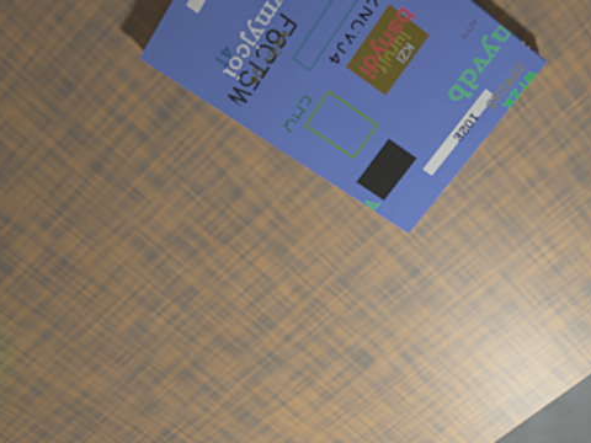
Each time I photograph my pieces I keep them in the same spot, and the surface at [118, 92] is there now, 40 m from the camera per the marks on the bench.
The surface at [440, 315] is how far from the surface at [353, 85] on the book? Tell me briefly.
Roughly 19.9 cm.

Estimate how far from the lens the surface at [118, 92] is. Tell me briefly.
40 m can't be right. It looks like about 40.5 cm.

